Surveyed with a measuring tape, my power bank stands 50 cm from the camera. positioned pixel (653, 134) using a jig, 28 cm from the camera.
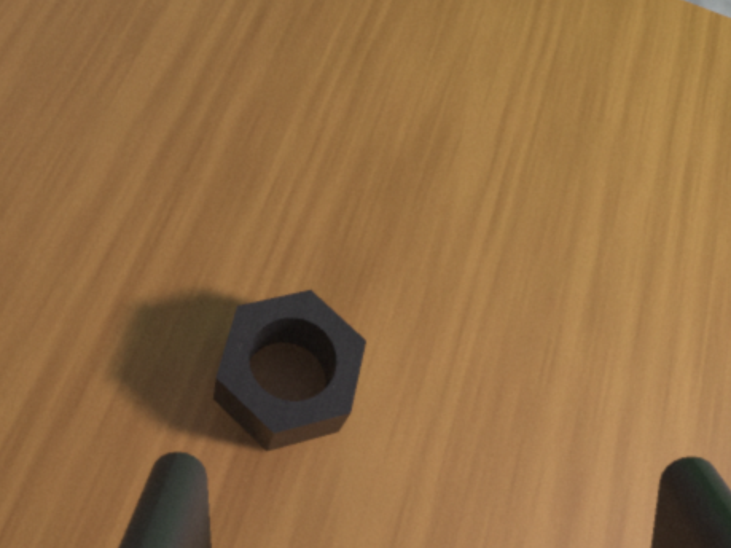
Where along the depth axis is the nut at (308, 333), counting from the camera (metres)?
0.217
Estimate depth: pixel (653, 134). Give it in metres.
0.28
